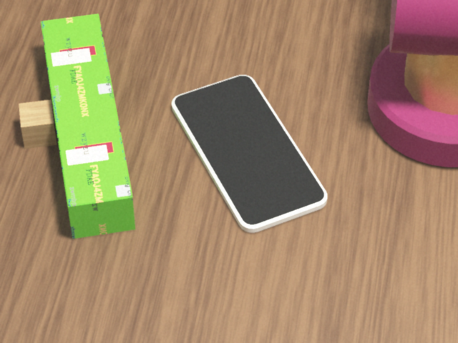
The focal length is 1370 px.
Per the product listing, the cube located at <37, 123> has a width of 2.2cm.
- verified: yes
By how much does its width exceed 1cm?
1.2cm
